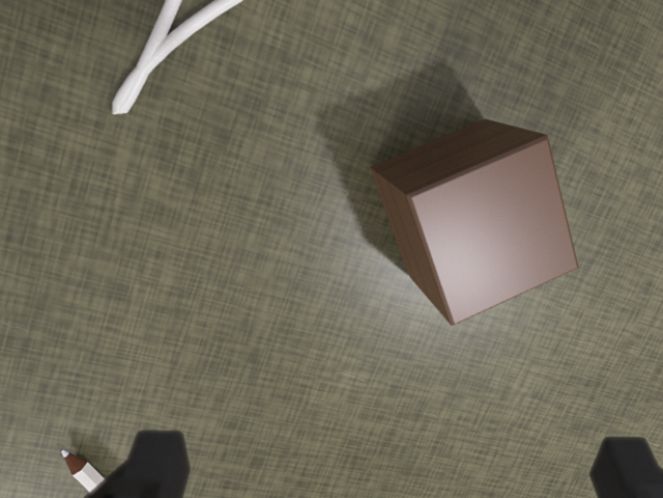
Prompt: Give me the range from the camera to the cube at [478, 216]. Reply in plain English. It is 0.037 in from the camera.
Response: 0.037 in can't be right. It looks like about 8.5 in.

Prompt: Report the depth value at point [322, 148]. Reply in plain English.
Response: Point [322, 148] sits about 10.1 in away.

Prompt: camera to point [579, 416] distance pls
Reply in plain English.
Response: 13 in from the camera.

